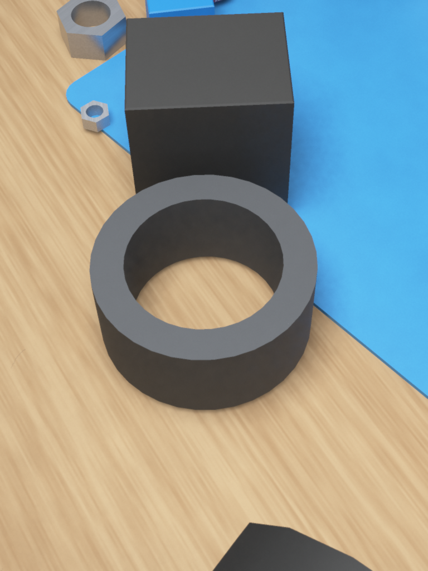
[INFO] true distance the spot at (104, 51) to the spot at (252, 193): 0.18 metres
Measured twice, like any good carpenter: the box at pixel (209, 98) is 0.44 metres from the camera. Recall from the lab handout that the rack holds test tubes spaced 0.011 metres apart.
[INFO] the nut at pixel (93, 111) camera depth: 0.55 metres
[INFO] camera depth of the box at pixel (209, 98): 0.44 metres
